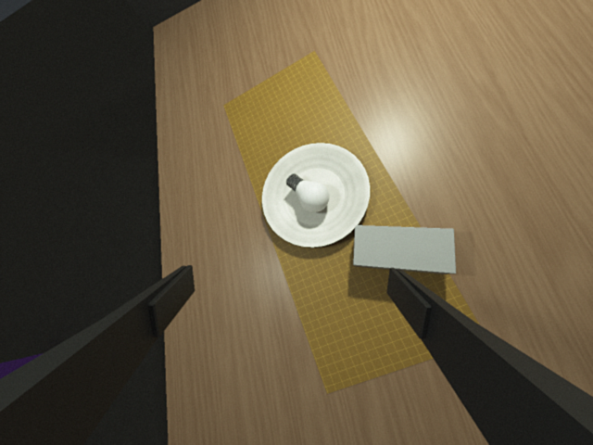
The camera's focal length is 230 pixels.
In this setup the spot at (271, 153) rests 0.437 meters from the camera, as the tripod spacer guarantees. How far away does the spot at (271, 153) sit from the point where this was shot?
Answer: 0.437 meters
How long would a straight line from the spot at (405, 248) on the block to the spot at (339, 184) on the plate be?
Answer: 0.147 meters
